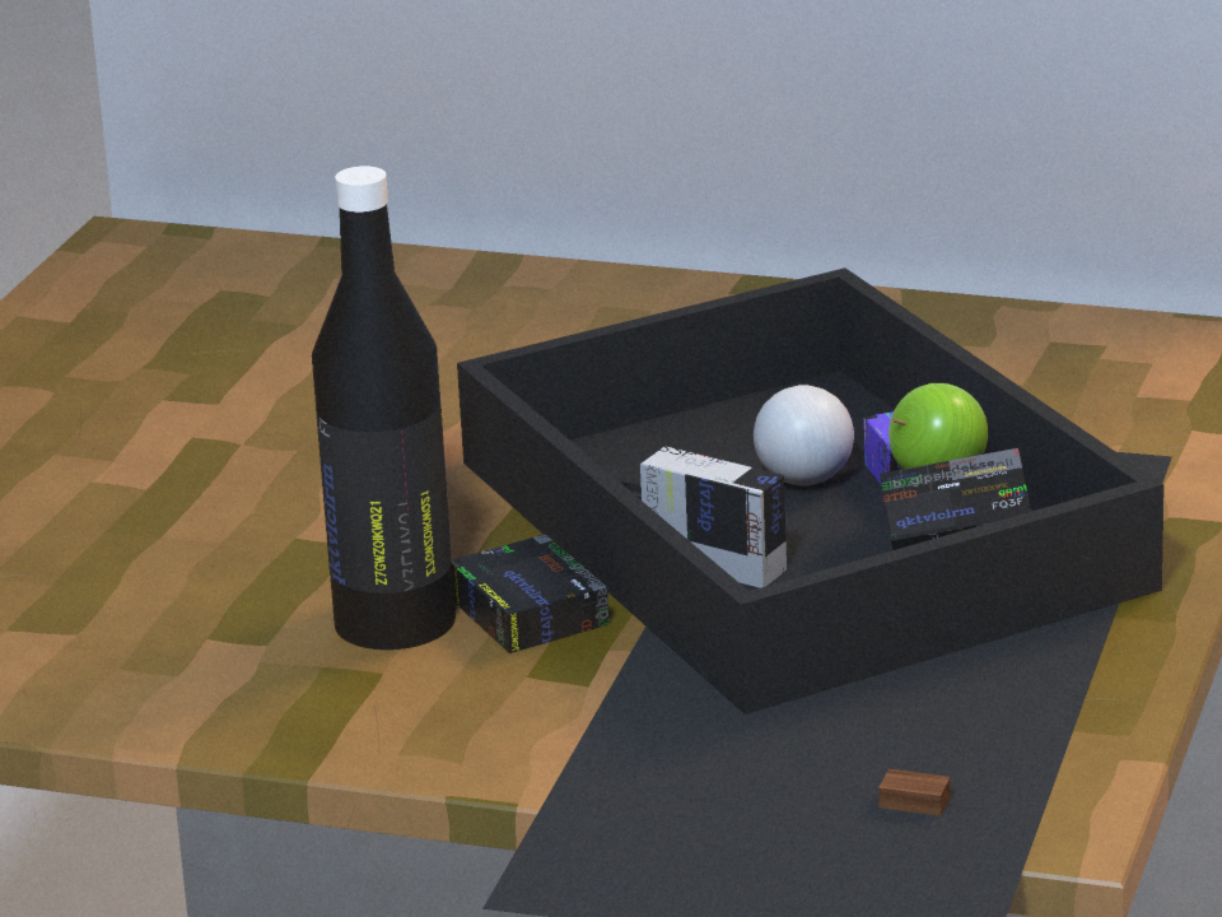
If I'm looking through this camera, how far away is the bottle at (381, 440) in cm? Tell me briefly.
I'd say 240 centimeters.
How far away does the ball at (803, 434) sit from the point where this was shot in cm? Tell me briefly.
Roughly 260 centimeters from the viewpoint.
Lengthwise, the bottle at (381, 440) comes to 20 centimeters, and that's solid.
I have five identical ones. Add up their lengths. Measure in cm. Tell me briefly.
That comes to 100 centimeters.
